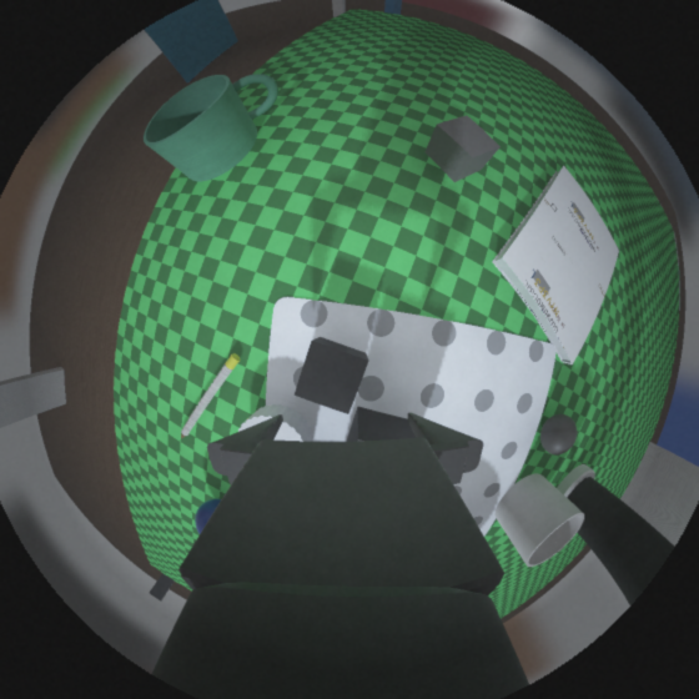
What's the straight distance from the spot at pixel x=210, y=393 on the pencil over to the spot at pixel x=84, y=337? 2.085 m
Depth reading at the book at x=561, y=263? 0.151 m
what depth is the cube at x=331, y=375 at 0.146 m
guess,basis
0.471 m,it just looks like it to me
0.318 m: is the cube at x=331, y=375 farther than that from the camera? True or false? false
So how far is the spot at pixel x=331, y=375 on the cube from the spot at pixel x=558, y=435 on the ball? 0.219 m
